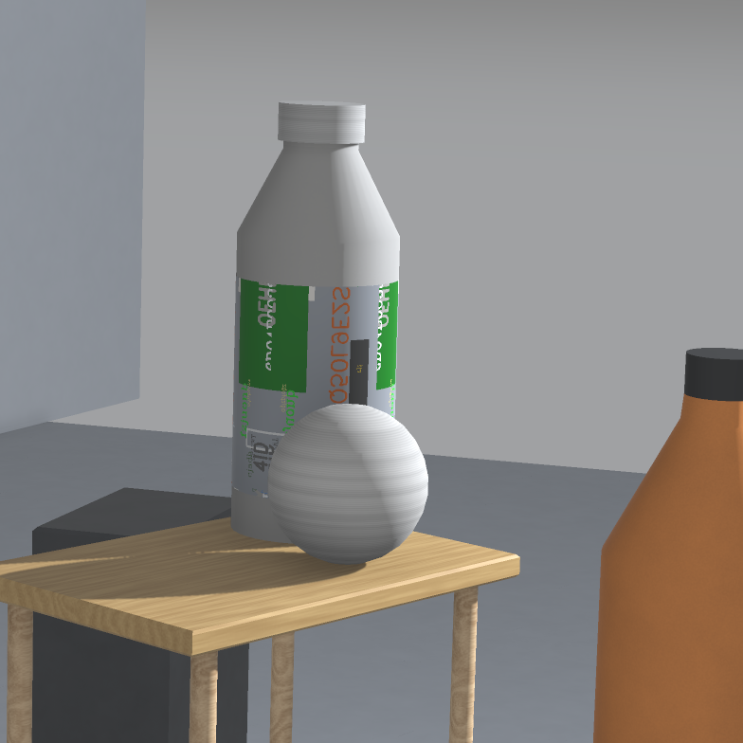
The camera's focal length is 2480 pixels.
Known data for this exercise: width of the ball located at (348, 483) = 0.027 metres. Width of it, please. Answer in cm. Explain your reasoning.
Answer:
Actual size = 2.7 cm (from the question)
So the width is 2.7 cm.
